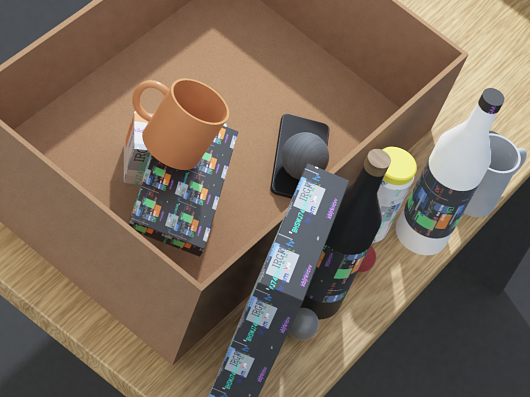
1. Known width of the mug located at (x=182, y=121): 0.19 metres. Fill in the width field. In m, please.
0.19
